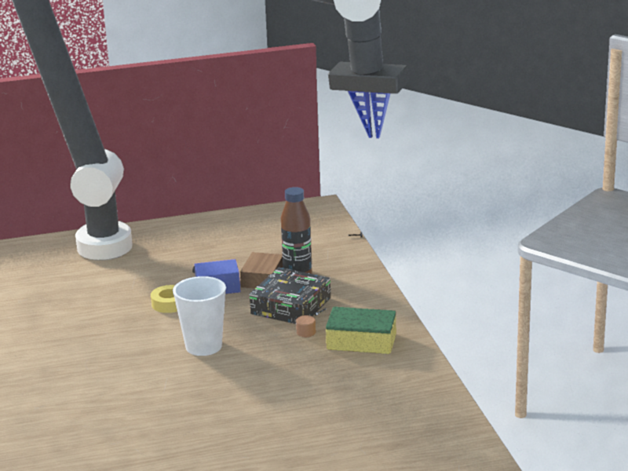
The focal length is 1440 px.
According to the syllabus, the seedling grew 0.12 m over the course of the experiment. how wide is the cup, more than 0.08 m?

no

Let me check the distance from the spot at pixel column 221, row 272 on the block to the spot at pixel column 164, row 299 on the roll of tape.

0.1 m

